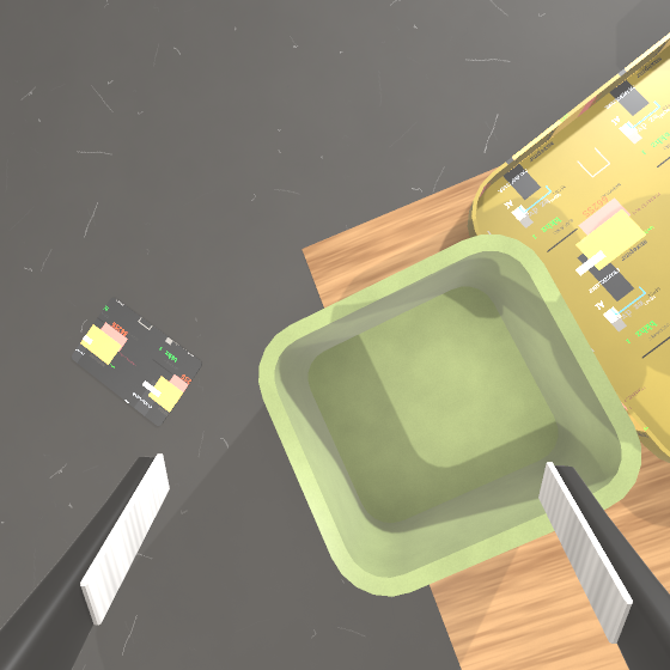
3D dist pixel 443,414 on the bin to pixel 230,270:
6.8 inches
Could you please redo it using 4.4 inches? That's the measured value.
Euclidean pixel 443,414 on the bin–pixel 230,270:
4.4 inches
